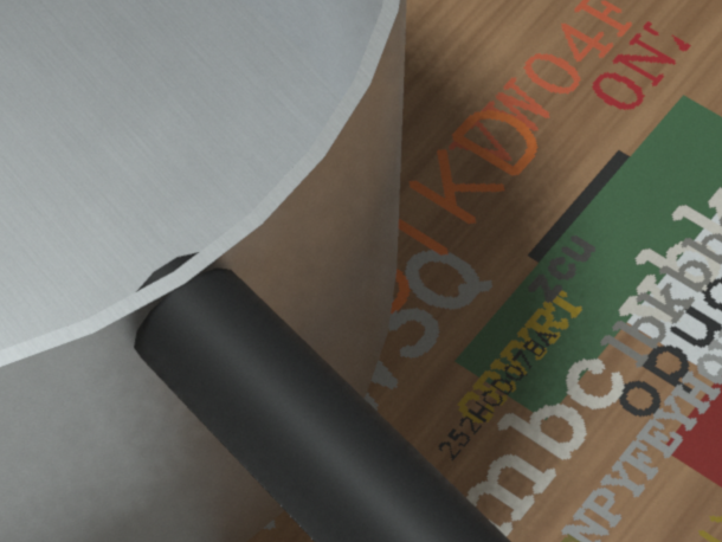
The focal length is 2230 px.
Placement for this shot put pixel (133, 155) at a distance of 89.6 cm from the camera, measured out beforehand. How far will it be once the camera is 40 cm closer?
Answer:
49.6 cm.
